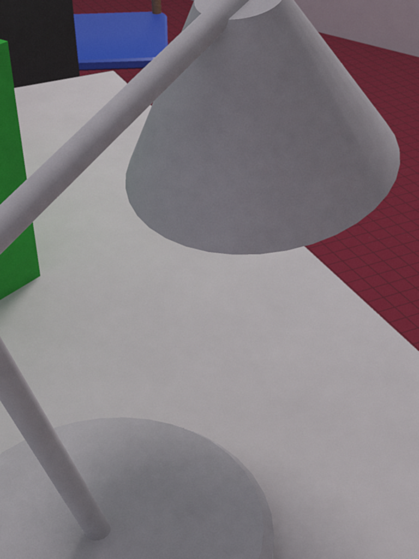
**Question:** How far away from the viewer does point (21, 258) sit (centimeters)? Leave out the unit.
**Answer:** 63.3

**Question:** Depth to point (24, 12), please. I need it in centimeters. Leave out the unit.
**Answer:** 109.9

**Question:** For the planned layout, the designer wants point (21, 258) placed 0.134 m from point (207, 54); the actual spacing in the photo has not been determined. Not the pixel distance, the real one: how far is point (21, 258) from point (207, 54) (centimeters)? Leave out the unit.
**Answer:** 28

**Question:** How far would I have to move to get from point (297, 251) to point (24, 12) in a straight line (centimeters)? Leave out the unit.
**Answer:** 59.1

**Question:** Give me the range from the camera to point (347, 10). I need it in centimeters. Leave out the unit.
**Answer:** 389.5

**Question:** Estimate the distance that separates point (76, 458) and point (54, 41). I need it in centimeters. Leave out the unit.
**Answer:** 77.1

